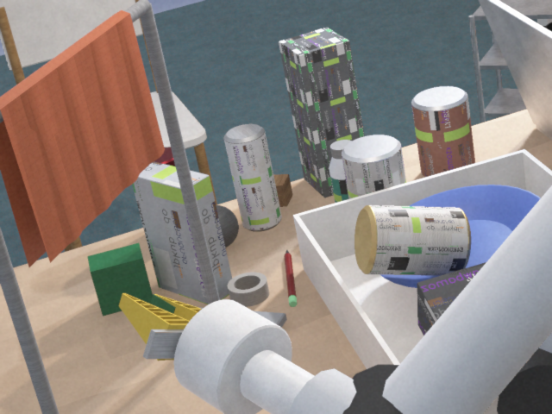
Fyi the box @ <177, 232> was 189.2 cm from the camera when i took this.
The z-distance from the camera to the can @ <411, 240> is 169.8 cm.
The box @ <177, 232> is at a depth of 189.2 cm.
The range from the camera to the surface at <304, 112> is 214.1 cm.
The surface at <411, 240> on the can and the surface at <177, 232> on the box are 39.4 cm apart.
